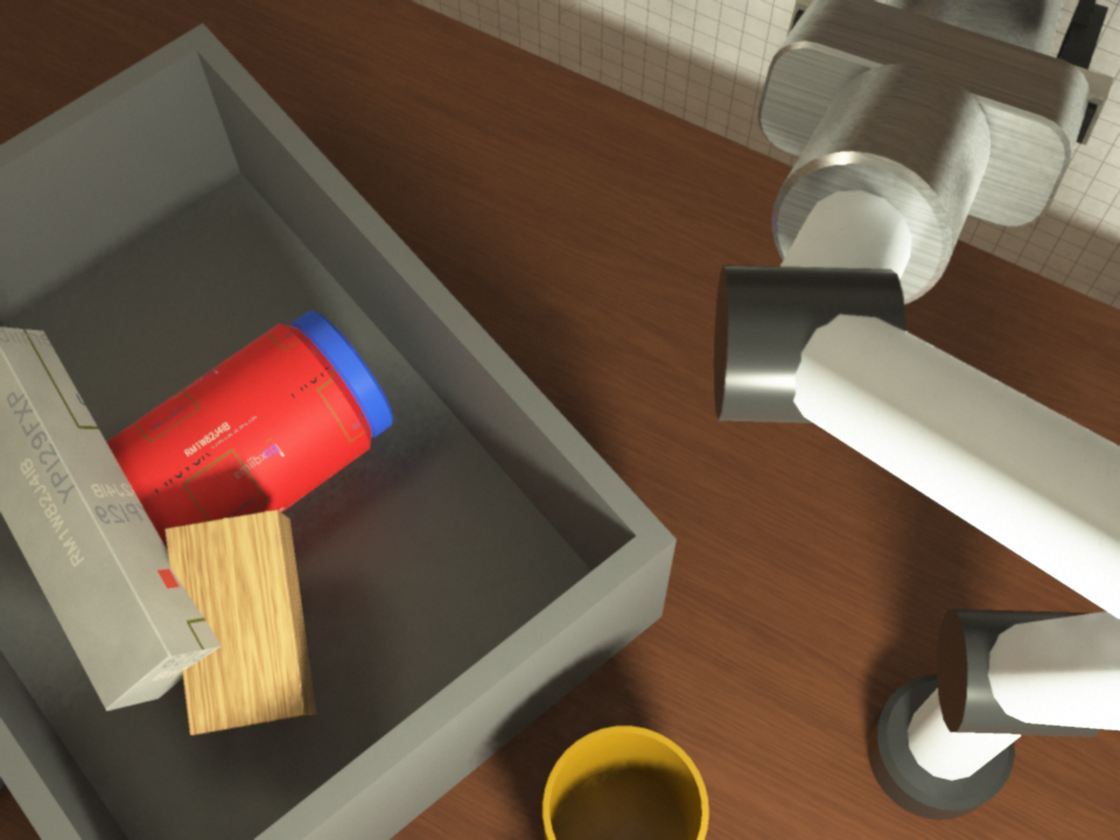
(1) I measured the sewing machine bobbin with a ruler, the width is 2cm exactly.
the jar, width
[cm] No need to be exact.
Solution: 8cm.
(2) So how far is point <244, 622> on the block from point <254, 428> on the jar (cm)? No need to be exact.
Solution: 11cm.
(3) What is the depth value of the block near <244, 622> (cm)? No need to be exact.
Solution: 68cm.
